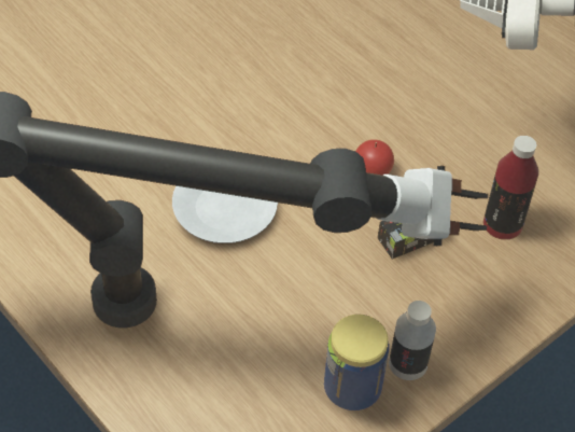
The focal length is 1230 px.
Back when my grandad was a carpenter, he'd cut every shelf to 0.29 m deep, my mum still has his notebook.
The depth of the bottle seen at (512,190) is 1.7 m.
